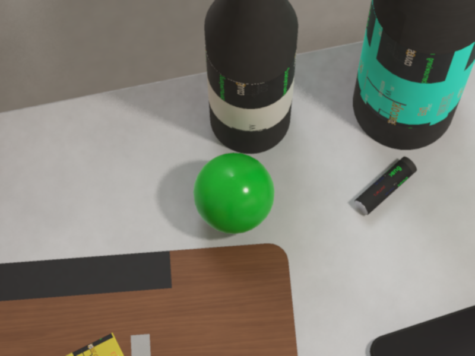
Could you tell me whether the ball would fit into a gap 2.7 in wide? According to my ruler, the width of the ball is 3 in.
No
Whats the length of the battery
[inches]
The true length of the battery, not its pixel size, is 2.8 in.
